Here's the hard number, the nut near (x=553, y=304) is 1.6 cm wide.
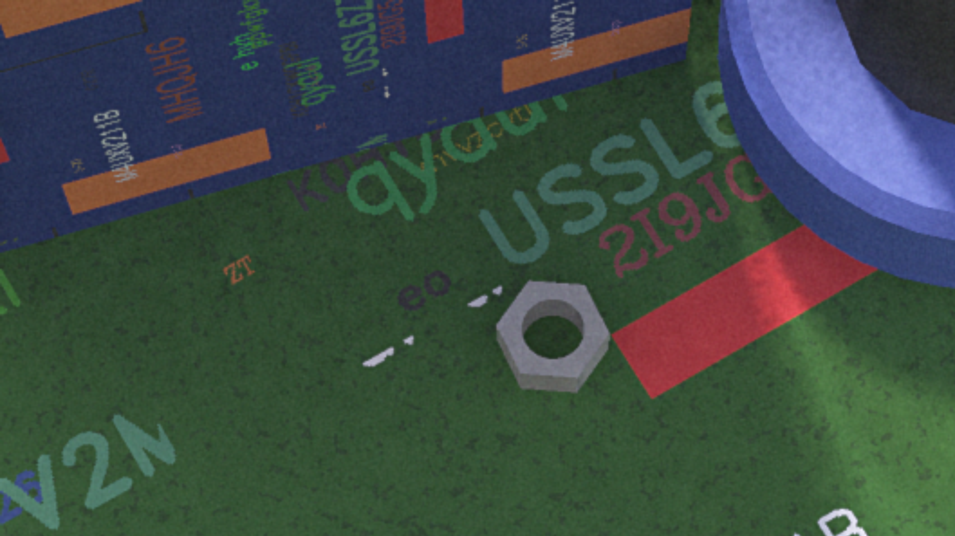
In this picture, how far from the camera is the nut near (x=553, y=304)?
50 cm from the camera.
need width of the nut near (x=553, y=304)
It's 1.6 cm, as stated.
